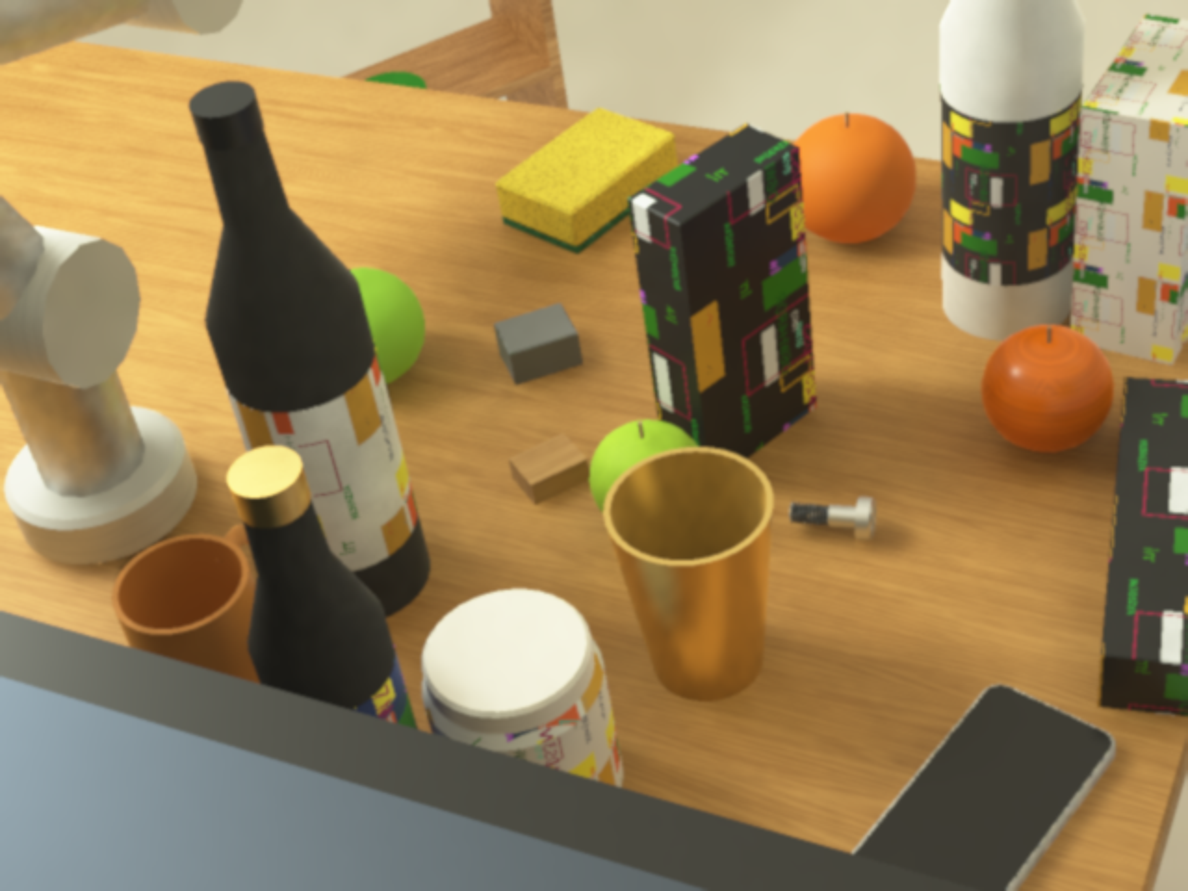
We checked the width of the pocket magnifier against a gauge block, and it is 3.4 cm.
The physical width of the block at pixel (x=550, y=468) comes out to 3.9 cm.
